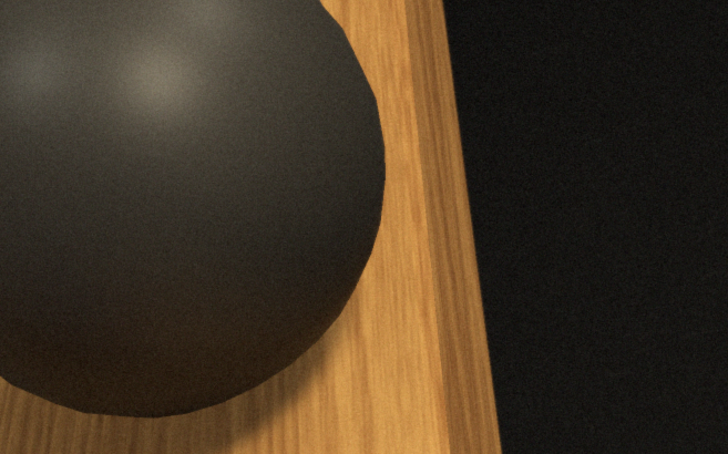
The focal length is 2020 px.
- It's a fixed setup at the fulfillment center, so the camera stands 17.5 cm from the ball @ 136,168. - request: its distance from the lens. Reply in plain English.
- Depth: 17.5 cm.
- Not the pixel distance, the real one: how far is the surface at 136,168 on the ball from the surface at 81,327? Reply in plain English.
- I get 1.6 cm.
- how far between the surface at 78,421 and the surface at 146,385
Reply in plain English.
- I get 3.1 cm.
